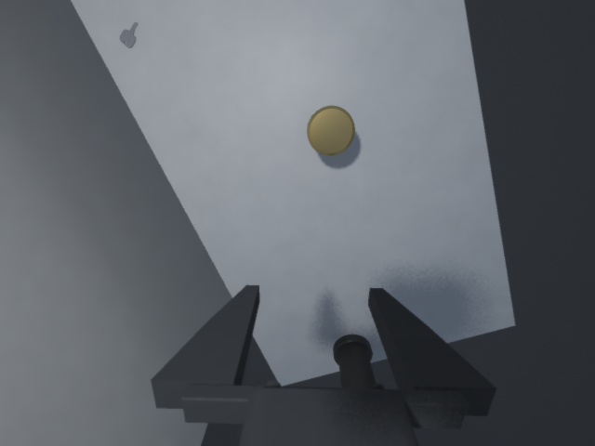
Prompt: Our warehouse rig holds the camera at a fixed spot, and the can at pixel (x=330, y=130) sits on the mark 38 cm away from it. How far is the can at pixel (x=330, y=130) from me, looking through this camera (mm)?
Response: 380

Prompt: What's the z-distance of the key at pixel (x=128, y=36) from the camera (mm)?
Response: 452

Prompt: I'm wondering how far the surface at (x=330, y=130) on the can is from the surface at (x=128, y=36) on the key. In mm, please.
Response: 366

